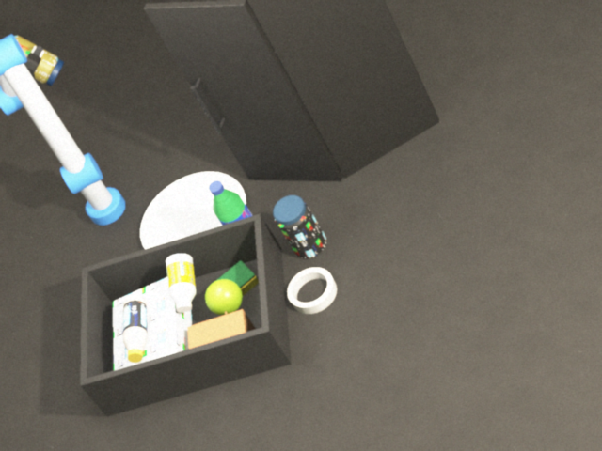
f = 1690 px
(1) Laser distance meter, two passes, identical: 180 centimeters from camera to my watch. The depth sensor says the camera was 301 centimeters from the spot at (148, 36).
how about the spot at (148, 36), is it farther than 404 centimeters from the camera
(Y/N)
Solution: N
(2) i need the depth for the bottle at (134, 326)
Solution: 247 centimeters
